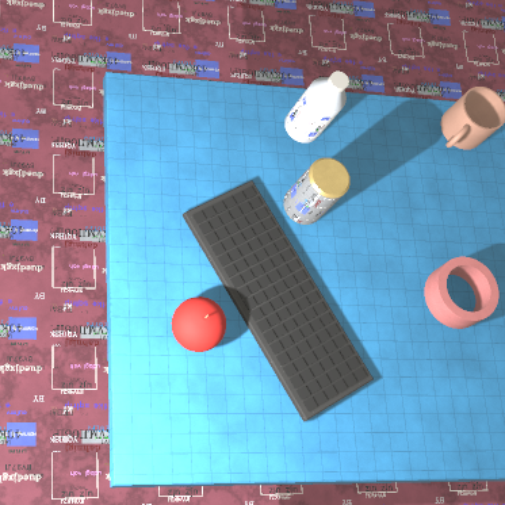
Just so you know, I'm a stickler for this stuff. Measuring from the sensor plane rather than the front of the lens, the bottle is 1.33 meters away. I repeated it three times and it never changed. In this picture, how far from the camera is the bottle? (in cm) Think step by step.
Depth: about 133.0 cm, as given
No estimate is needed, so the answer is 133.0 cm.
